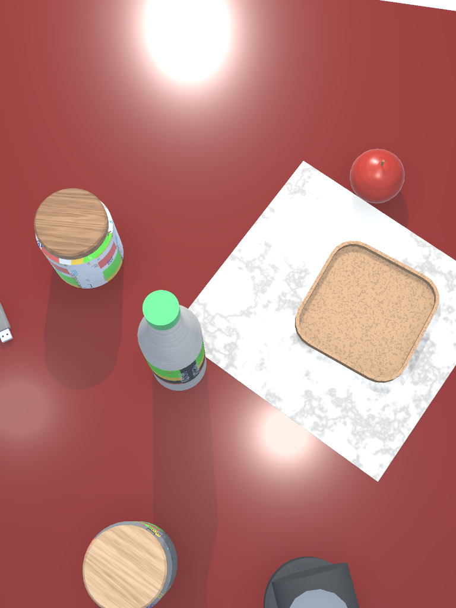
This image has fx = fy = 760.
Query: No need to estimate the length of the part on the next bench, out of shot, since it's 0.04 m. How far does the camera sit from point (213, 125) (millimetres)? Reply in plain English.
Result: I'd say 925 mm.
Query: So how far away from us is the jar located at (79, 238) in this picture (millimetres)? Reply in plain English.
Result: Depth: 770 mm.
